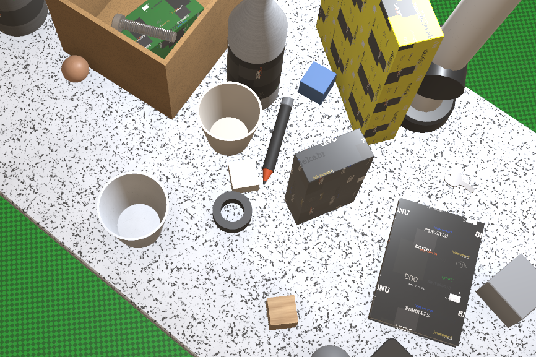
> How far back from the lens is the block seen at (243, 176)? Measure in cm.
around 116.2 cm
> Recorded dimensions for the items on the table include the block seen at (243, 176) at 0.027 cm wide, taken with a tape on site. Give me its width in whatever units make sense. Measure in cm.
About 3.7 cm, going by the photo. Is 0.027 cm a typo?
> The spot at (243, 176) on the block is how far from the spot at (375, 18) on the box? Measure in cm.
around 29.9 cm
